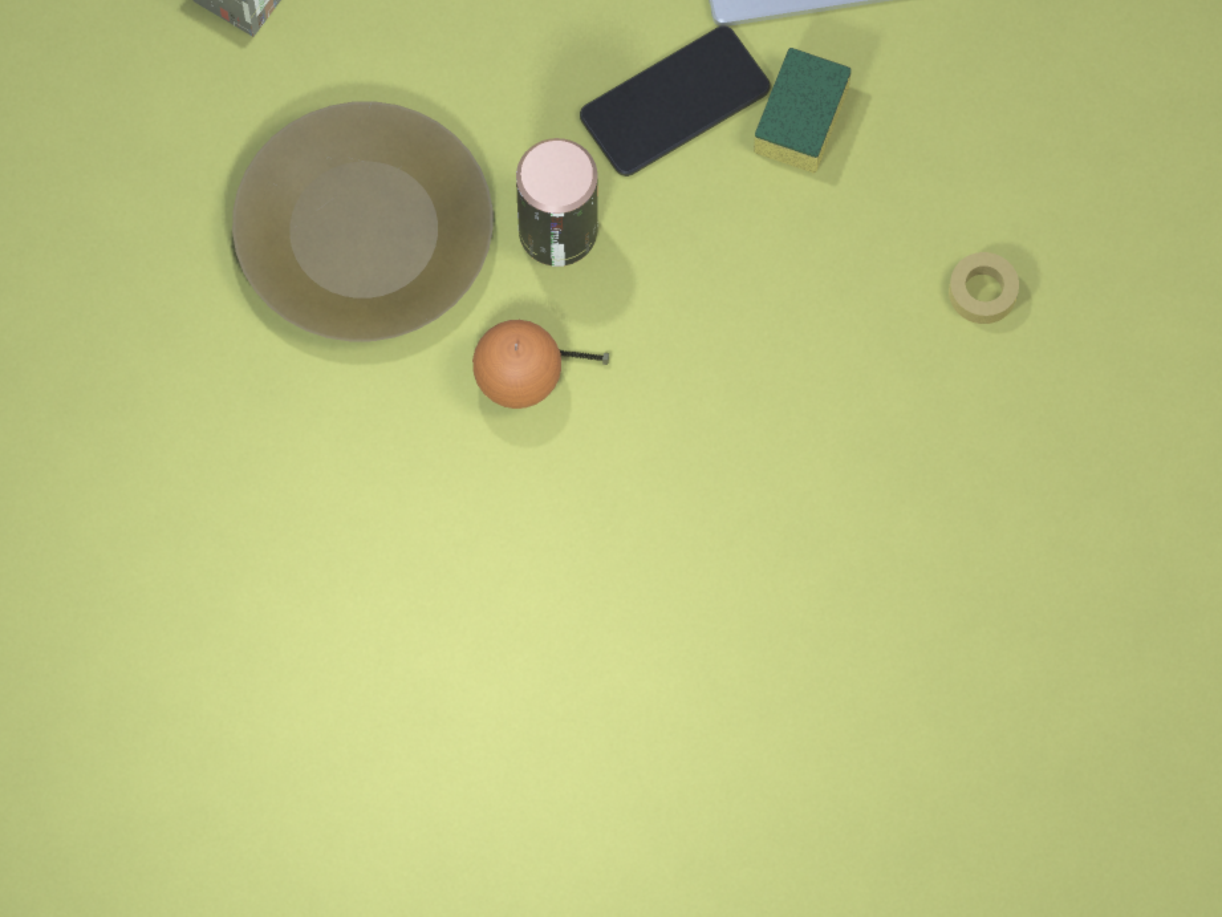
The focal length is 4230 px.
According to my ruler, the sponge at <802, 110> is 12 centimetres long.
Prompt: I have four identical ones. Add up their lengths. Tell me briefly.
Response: It works out to 48 centimetres.

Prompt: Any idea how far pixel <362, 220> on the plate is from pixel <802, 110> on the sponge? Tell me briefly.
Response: I get 49 centimetres.

